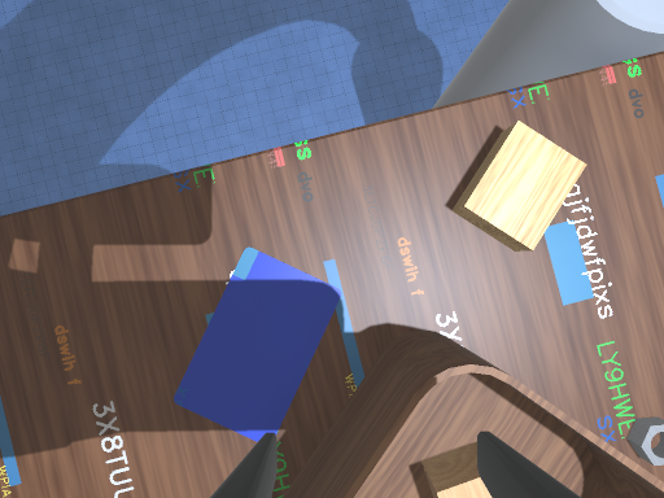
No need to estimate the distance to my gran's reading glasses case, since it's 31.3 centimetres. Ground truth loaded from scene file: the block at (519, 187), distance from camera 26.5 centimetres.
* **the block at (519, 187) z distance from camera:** 26.5 centimetres
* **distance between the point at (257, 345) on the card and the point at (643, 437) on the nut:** 25 centimetres
